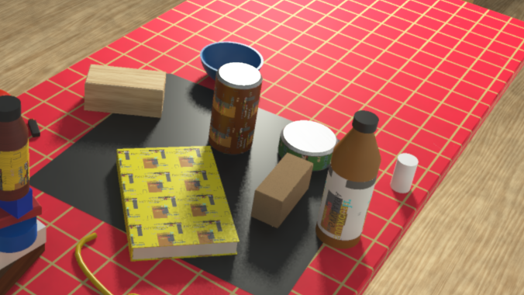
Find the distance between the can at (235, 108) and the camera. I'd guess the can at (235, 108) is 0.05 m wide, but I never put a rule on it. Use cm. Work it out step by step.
Real size: about 6.4 cm
Endpoints: (212, 105), (257, 112)
Apparent size = sqrt((257 - 212)^2 + (112 - 105)^2) = 46 px
Focal length: about 810 px
Depth = focal length * real size / apparent size = 810 * 6.4 / 46 = 112.7 cm
